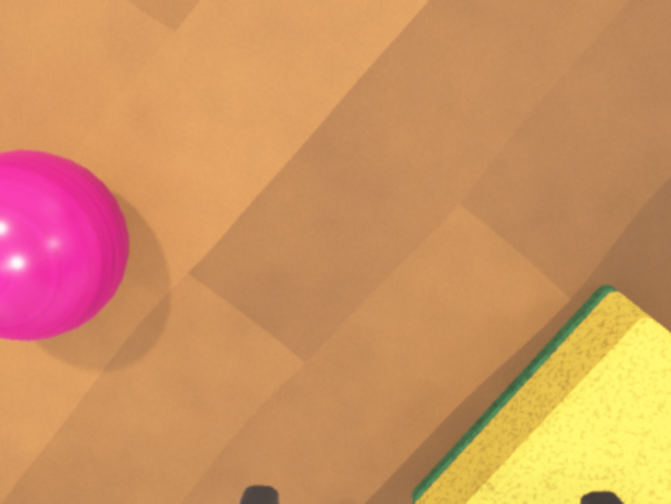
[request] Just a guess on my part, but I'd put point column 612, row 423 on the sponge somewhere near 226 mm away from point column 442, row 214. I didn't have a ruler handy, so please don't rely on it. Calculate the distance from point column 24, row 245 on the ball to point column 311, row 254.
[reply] Between point column 24, row 245 on the ball and point column 311, row 254, the distance is 81 mm.
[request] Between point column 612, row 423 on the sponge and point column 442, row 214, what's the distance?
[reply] Going straight from point column 612, row 423 on the sponge to point column 442, row 214 covers 75 mm.
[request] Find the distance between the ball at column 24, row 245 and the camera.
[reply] The range from the camera to the ball at column 24, row 245 is 156 mm.
